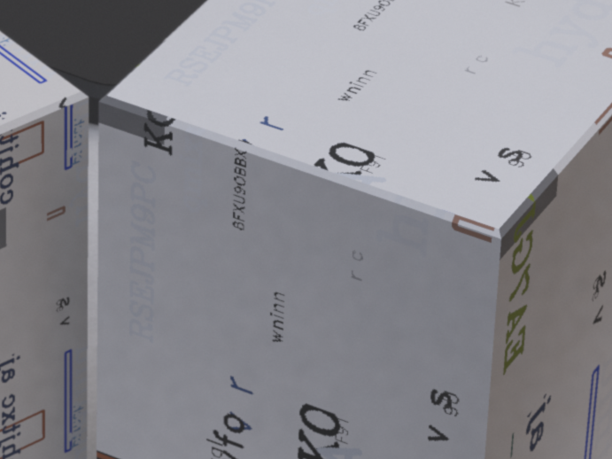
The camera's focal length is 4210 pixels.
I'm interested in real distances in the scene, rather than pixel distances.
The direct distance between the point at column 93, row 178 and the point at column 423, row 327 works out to 14 centimeters.
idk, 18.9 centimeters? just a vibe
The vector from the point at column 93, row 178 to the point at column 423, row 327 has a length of 14 centimeters.
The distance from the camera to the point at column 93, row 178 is 68.9 centimeters.
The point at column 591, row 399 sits 60.1 centimeters from the camera.
